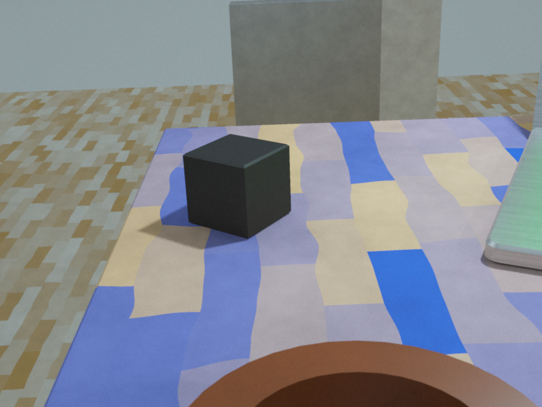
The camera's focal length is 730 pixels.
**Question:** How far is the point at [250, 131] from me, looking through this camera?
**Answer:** 0.631m.

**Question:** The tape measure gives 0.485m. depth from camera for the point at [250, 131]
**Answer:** 0.485m.

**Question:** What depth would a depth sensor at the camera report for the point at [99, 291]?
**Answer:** 0.293m.

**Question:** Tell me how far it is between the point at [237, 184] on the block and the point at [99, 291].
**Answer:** 0.076m.

